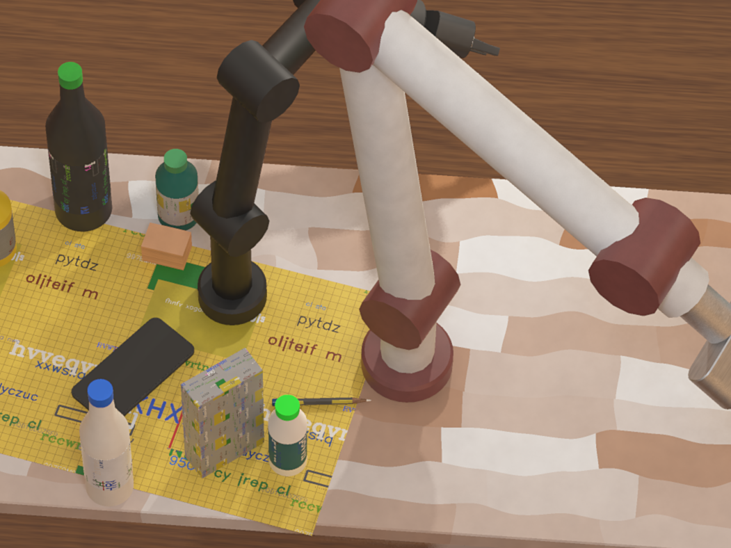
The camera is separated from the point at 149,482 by 4.18 m.
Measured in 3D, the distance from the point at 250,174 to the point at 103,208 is 0.35 m.
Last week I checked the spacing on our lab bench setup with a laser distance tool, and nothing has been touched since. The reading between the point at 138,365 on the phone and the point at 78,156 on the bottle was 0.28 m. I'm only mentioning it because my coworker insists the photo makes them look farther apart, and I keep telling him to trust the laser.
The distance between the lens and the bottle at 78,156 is 4.29 m.
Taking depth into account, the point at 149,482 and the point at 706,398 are 0.72 m apart.
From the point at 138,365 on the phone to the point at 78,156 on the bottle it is 0.28 m.
